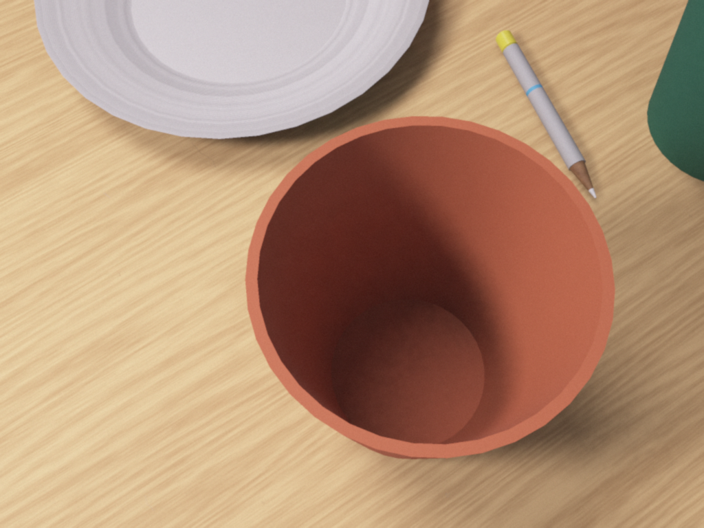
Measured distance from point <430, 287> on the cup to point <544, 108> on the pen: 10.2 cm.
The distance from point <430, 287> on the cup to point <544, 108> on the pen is 10.2 cm.
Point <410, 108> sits 31.9 cm from the camera.
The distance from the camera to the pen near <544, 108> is 30.8 cm.
